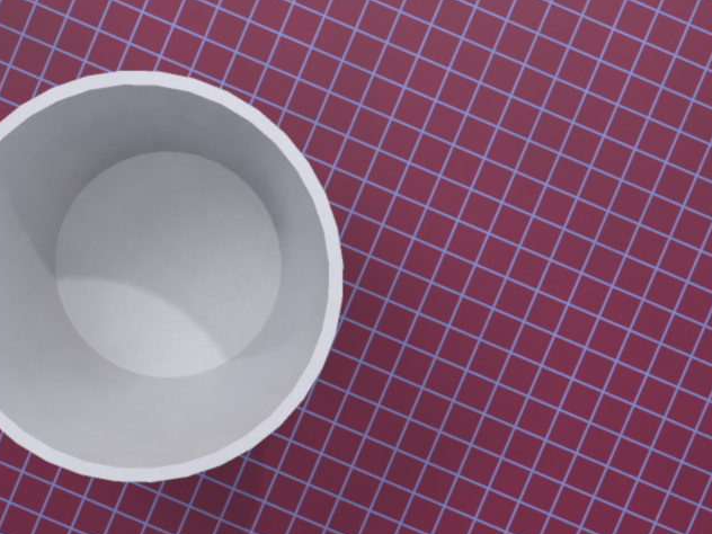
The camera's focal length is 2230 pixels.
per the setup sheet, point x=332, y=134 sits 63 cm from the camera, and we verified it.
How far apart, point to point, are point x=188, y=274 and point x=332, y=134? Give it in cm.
5.7 cm.
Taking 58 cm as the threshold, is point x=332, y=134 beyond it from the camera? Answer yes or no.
Yes.
